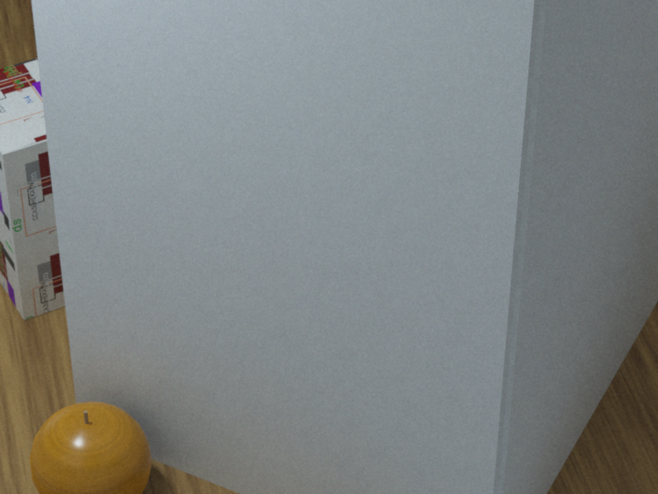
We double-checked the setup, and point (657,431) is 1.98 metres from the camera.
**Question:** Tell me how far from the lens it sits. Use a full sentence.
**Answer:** The camera is separated from point (657,431) by 1.98 metres.

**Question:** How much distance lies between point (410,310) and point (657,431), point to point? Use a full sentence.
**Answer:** Between point (410,310) and point (657,431), the distance is 0.42 metres.

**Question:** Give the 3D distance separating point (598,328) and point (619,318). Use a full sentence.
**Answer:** Measured point to point, point (598,328) and point (619,318) are 0.08 metres apart.

